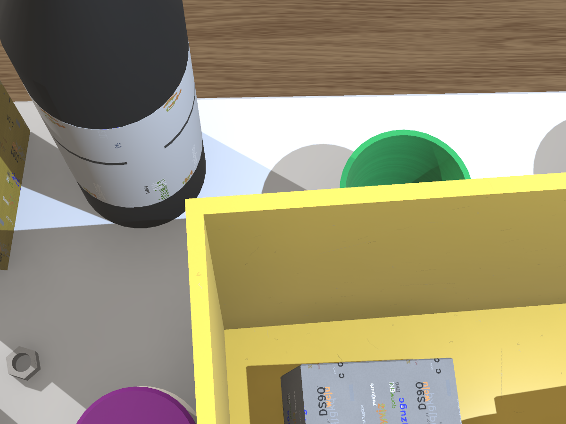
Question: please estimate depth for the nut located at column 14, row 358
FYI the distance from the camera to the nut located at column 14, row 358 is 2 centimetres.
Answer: It looks closer to 51.8 centimetres, so I'd double-check that 2 centimetres.

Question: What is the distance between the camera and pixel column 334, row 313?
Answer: 51.1 centimetres

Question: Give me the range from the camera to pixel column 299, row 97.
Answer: 57.8 centimetres

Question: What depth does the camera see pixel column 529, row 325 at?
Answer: 53.5 centimetres

